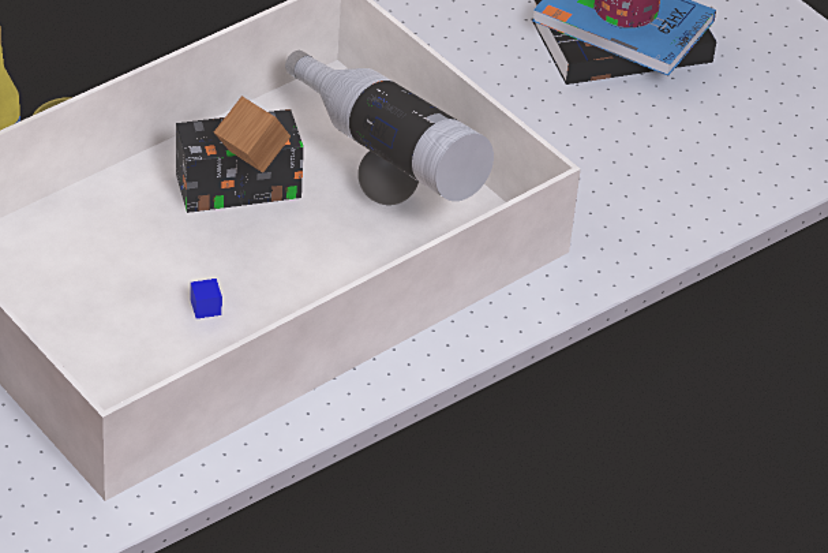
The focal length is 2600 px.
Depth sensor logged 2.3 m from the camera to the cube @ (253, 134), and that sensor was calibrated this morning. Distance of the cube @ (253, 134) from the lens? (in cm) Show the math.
Distance ~ 230.0 cm (your figure)
Answer: 230.0 cm
